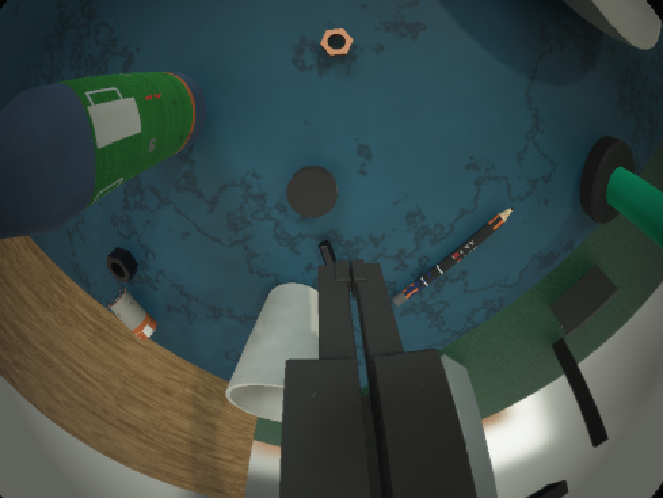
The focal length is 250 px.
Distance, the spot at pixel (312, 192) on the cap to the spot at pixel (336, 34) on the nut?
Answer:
10 cm.
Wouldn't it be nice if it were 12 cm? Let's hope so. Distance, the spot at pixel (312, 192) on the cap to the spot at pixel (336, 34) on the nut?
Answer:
10 cm.
